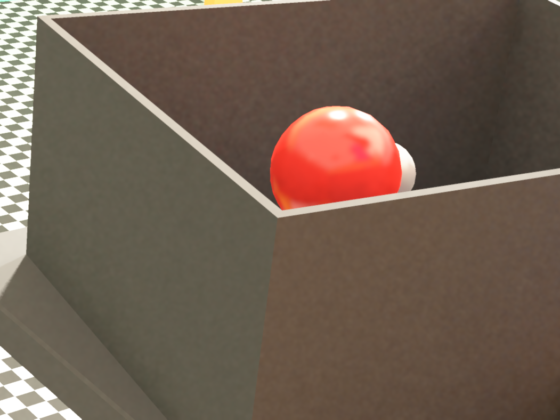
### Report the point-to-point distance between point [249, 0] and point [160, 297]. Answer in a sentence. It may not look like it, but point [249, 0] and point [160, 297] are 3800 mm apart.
A straight line from point [249, 0] to point [160, 297] would be 3800 mm long.

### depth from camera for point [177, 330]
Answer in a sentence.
The camera is separated from point [177, 330] by 875 mm.

